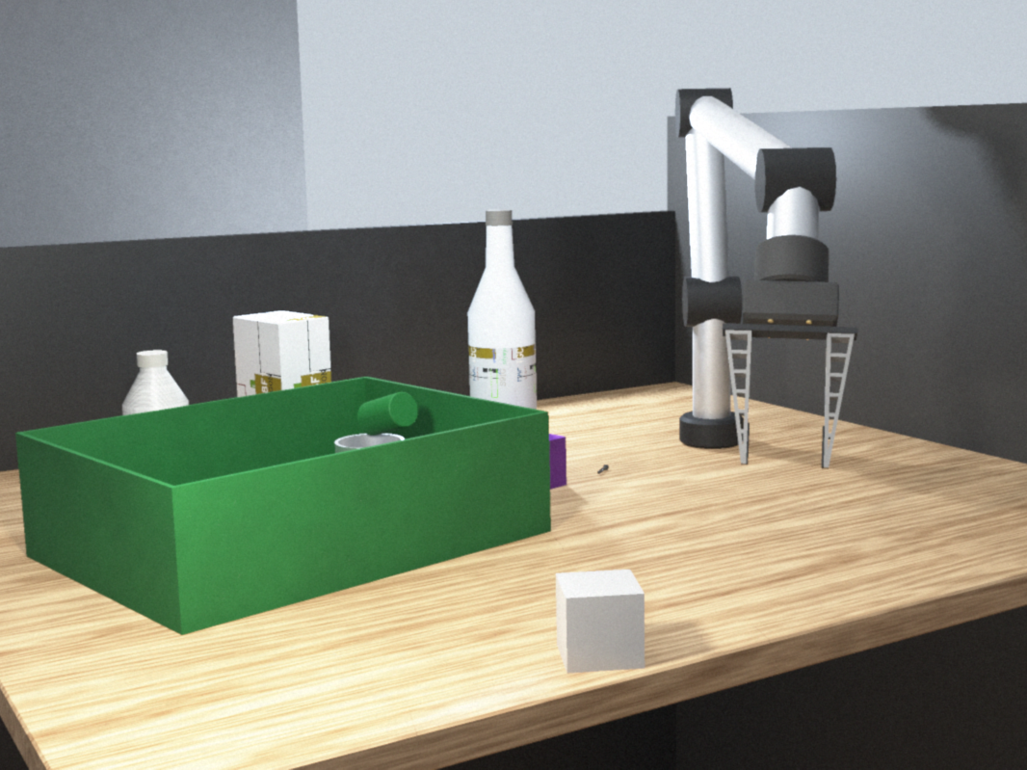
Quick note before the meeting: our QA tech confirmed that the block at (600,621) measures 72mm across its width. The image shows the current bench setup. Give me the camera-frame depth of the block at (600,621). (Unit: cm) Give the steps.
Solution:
Actual span = 7.2 cm, as given
Edge pixels: (557, 622), (644, 620)
Span in the image = sqrt((644 - 557)^2 + (622 - 620)^2) = 87 px
Focal length: about 1380 px
Distance from the camera = focal length * actual span / span in the image = 1380 * 7.2 / 87 = 114.2 cm
